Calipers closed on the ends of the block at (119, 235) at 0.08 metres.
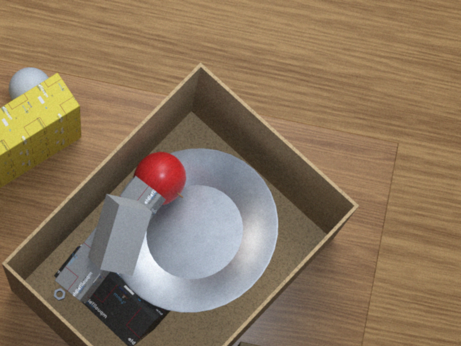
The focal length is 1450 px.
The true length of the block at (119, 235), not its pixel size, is 0.08 metres.
